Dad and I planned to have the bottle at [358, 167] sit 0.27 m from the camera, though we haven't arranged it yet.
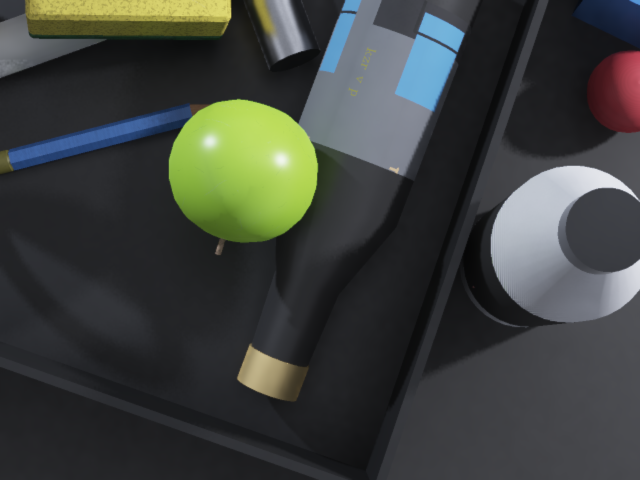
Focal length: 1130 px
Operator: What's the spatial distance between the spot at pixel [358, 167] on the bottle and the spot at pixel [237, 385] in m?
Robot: 0.129 m
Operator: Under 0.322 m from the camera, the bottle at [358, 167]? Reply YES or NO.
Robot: NO
